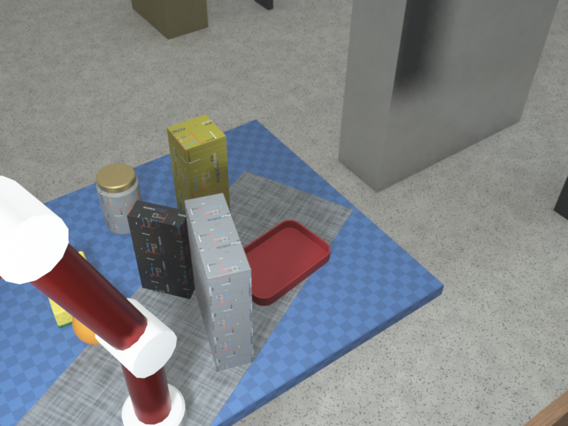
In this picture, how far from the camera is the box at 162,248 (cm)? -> 99.4
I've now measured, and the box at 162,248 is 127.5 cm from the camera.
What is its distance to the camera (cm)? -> 127.5
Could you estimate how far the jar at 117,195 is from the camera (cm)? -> 141.4
